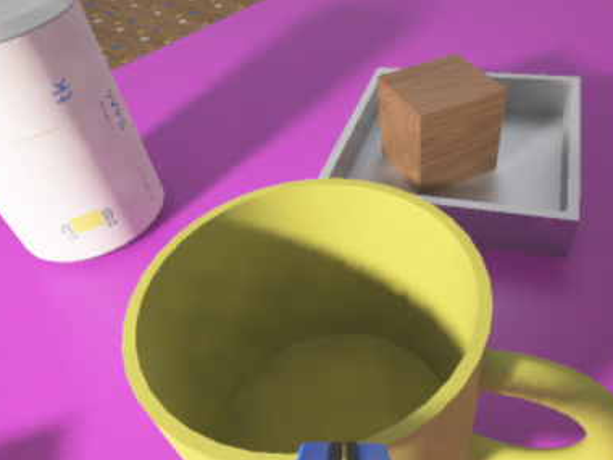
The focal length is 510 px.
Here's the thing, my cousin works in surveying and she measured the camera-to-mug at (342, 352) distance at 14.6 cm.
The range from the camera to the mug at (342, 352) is 14.6 cm.
